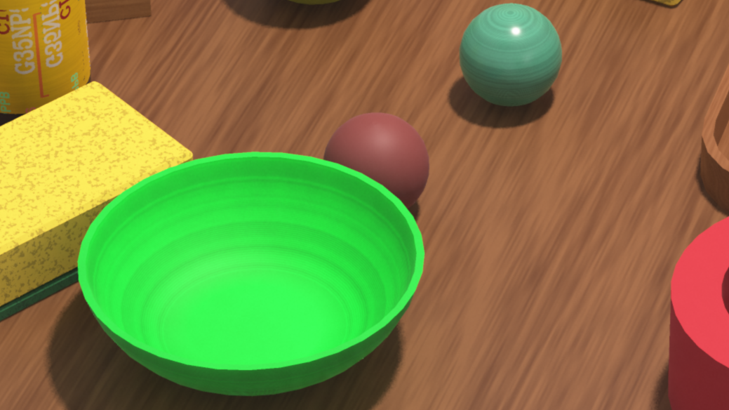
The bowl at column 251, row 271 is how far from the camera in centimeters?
155 cm
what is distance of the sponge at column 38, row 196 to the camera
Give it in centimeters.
154 cm
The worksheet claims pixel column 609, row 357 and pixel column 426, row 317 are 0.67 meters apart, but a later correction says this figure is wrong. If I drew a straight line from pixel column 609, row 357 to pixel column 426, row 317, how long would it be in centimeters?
7 cm
